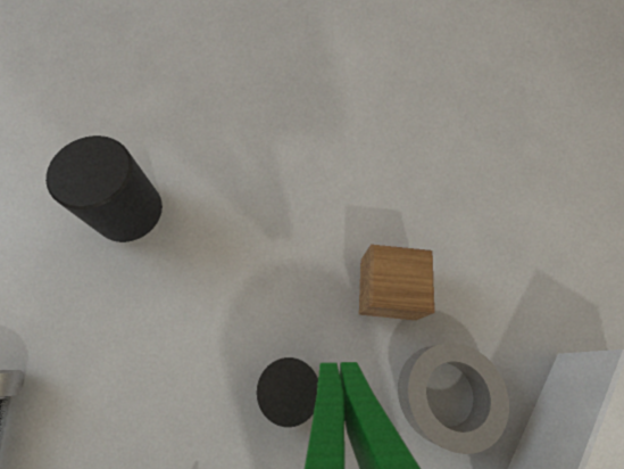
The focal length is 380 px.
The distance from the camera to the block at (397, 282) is 20cm.
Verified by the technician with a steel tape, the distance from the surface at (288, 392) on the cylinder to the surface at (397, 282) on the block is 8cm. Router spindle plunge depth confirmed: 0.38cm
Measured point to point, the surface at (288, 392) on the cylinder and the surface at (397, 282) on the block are 8cm apart.
